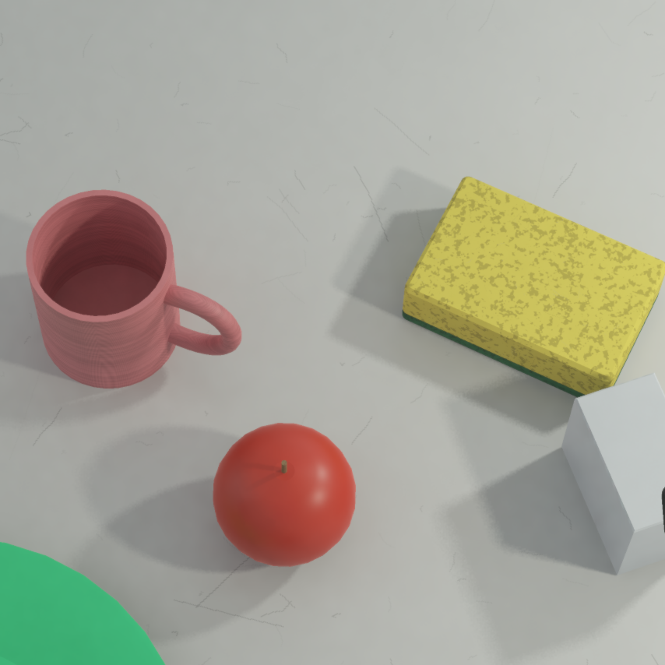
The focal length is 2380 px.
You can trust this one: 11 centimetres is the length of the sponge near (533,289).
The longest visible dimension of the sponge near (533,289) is 11 centimetres.
